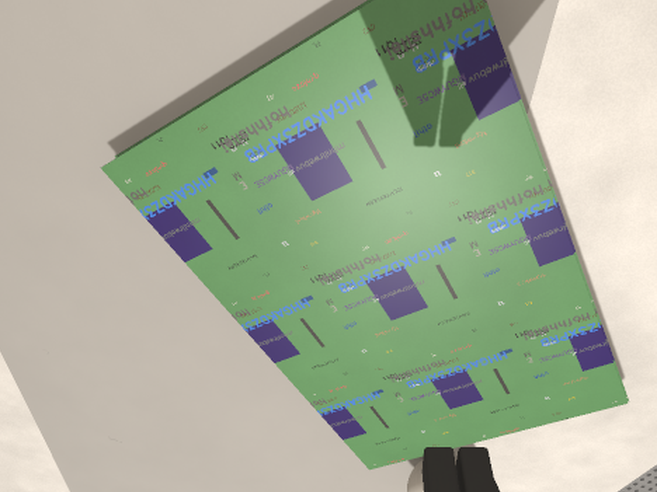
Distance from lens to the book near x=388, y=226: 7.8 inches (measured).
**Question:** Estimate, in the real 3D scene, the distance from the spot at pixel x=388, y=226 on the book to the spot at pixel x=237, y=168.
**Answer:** It comes to 2.4 inches.

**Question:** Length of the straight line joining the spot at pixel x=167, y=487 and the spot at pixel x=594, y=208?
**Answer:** Straight line: 12.9 inches.

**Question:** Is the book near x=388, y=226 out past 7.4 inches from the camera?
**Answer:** yes

